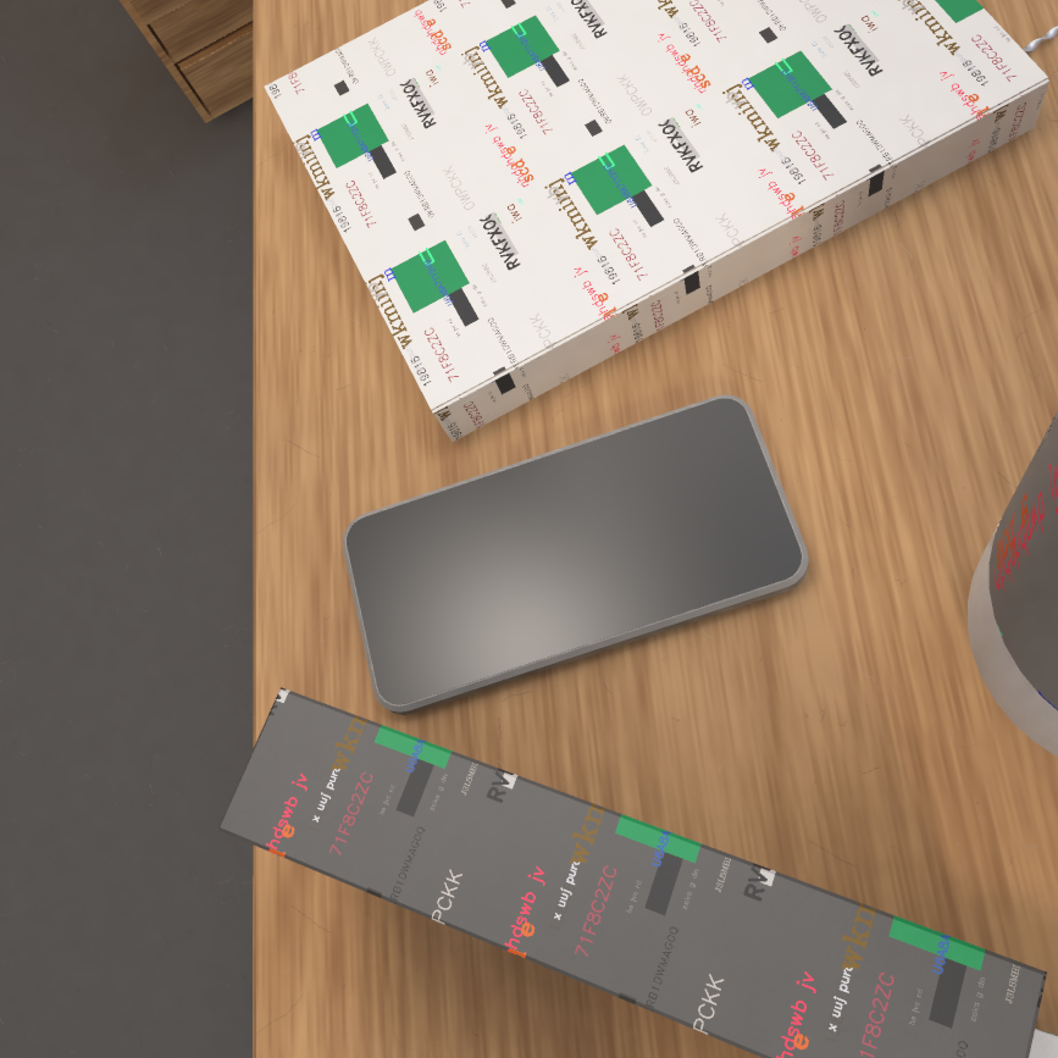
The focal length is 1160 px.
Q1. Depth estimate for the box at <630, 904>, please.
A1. 249 millimetres

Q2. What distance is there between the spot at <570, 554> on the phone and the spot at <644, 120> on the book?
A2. 155 millimetres

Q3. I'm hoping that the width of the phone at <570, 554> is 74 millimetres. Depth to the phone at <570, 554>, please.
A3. 365 millimetres

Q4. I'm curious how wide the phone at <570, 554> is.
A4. 68 millimetres

